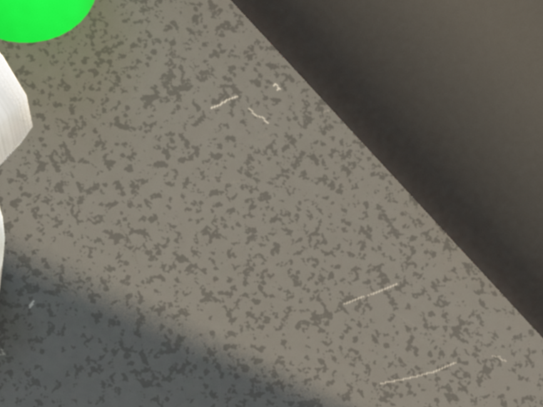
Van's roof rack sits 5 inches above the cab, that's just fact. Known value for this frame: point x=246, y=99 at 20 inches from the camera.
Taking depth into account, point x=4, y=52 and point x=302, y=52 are 10 inches apart.
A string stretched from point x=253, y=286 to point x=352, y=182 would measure 2 inches.
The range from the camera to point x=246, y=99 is 20 inches.
